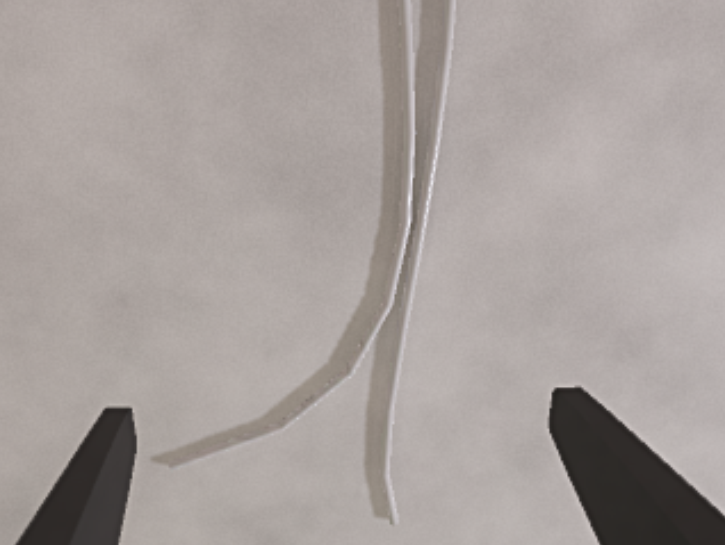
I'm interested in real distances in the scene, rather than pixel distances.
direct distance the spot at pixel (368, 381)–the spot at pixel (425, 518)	6.6 cm
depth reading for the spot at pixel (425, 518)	26.5 cm
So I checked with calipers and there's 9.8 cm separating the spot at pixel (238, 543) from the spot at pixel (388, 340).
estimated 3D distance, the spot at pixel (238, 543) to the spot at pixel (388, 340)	9.8 cm
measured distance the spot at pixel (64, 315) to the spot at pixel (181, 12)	9.7 cm
